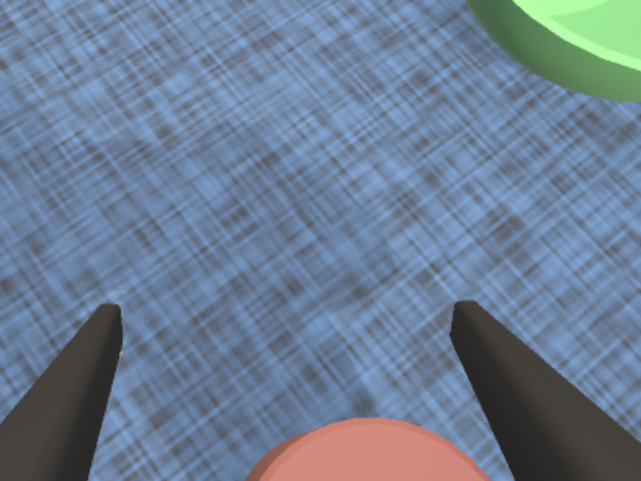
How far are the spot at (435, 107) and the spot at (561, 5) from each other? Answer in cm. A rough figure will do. around 6cm
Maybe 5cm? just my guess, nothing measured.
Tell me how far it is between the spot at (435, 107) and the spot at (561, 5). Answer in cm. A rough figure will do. around 6cm
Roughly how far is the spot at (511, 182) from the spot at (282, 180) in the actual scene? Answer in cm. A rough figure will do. around 7cm
